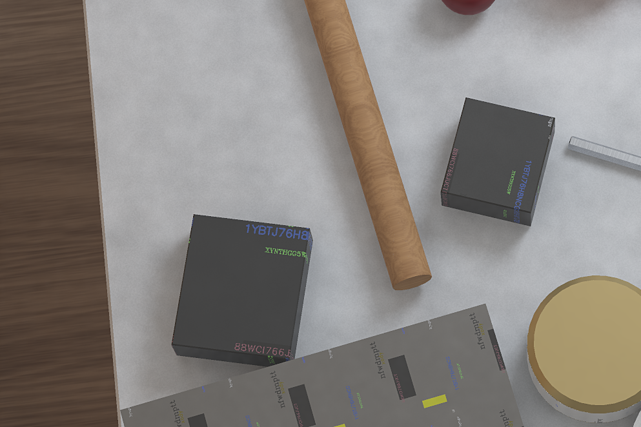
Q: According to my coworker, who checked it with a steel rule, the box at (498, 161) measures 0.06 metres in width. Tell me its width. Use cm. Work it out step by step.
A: Real size ≈ 6.0 cm (your figure)
There's nothing to calculate: the width is 6.0 cm.
